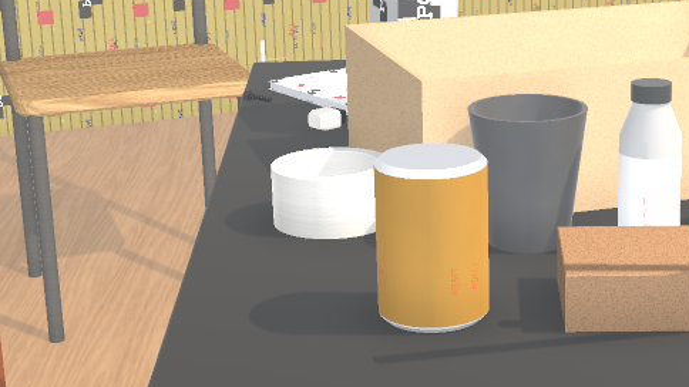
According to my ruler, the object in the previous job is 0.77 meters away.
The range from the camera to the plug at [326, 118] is 1.44 meters.
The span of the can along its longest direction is 0.12 meters.
